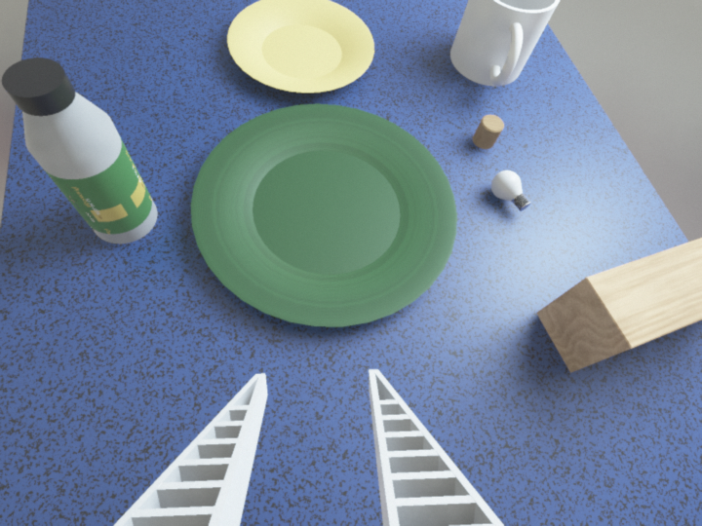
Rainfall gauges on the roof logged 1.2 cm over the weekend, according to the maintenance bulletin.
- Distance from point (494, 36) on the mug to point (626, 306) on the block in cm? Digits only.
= 28.8
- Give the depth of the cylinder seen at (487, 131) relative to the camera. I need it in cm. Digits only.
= 40.7
